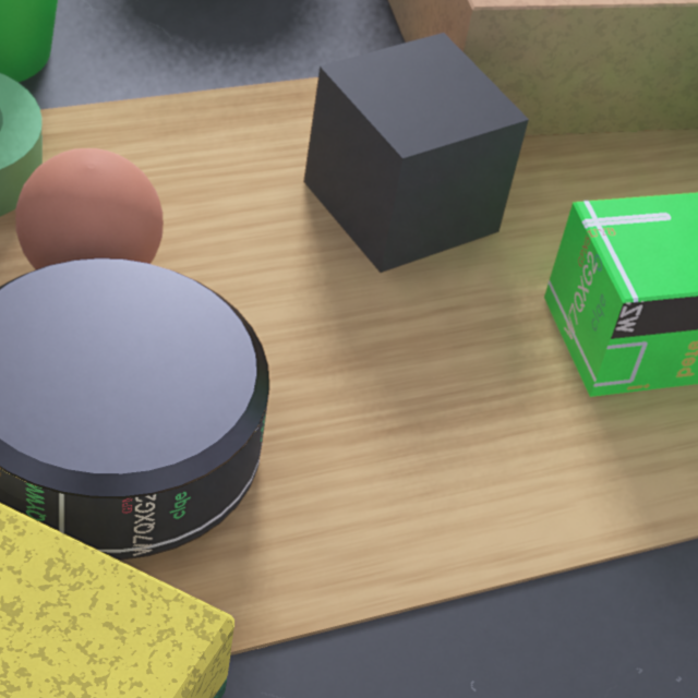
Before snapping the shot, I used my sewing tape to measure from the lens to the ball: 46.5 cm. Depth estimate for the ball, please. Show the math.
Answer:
Depth ≈ 46.5 cm (your figure)
So the depth is 46.5 cm.
